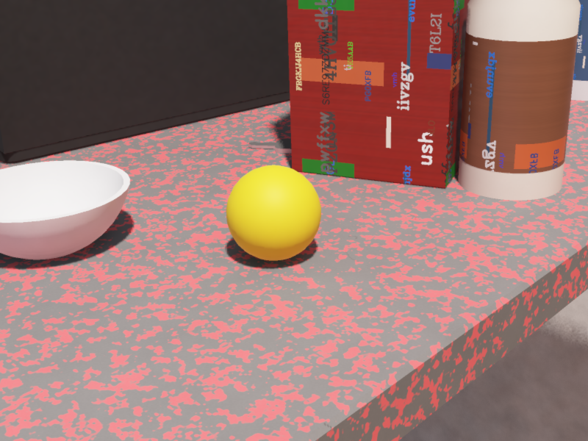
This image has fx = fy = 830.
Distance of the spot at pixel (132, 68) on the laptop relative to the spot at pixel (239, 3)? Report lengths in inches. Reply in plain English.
A straight line from the spot at pixel (132, 68) on the laptop to the spot at pixel (239, 3) would be 3.6 in long.
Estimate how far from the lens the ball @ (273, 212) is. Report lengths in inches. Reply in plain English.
Relative to the camera, the ball @ (273, 212) sits at a depth of 13.9 in.
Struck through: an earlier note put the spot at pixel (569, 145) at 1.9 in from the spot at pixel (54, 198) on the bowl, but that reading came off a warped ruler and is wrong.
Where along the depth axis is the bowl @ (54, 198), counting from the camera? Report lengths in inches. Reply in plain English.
The distance from the camera to the bowl @ (54, 198) is 16.8 in.
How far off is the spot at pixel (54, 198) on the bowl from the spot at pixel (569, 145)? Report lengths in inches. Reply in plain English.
Going straight from the spot at pixel (54, 198) on the bowl to the spot at pixel (569, 145) covers 12.4 in.
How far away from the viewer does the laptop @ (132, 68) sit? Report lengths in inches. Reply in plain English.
The range from the camera to the laptop @ (132, 68) is 21.4 in.
